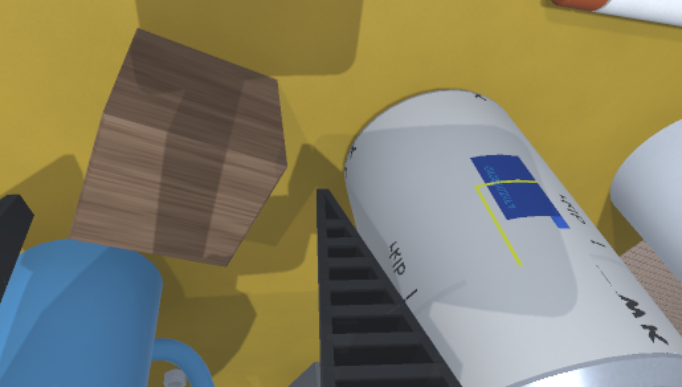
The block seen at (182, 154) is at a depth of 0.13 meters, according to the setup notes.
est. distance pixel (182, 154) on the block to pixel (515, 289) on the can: 0.102 meters
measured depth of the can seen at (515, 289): 0.127 meters
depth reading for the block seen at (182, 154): 0.13 meters
